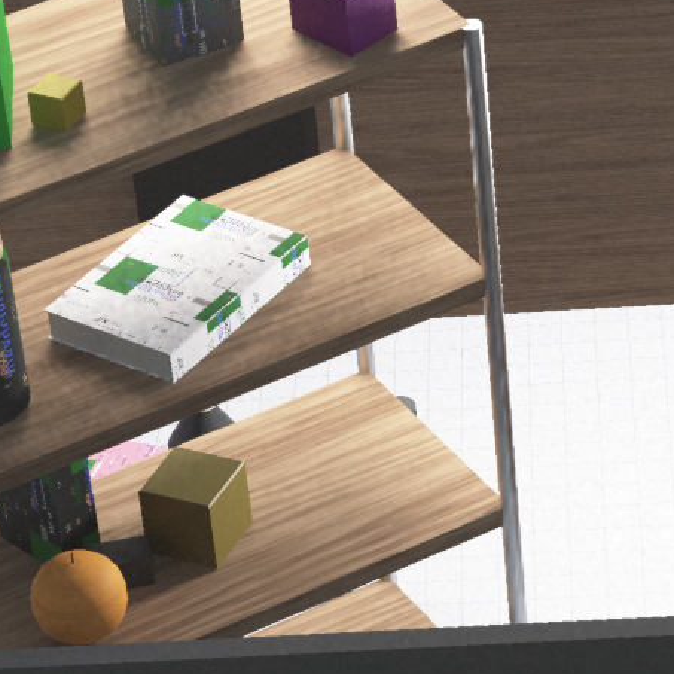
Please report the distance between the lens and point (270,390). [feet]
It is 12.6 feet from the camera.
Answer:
12.6 feet
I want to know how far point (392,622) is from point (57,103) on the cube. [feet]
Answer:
2.5 feet
